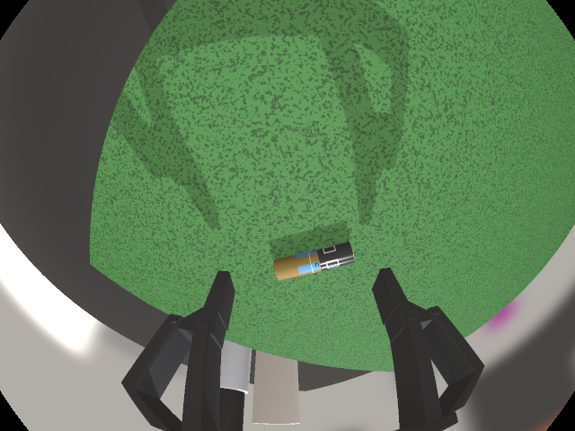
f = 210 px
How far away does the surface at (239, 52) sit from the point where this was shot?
73 mm
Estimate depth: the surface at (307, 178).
108 mm
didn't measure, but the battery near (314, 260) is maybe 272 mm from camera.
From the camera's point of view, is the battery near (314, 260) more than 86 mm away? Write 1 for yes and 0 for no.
1
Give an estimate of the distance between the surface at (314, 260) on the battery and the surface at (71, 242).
2674 mm
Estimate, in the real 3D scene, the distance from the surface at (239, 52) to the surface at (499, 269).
356 mm
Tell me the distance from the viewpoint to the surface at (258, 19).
64 mm
